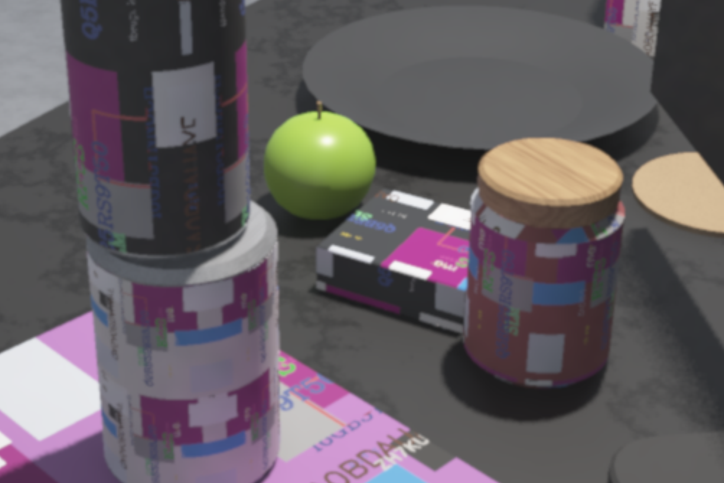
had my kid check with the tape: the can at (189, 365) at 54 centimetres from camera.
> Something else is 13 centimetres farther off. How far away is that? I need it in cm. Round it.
It works out to 67 centimetres.
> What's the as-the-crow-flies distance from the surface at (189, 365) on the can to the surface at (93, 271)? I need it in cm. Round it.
It comes to 5 centimetres.
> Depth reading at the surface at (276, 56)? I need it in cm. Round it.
The camera is 100 centimetres from the surface at (276, 56).
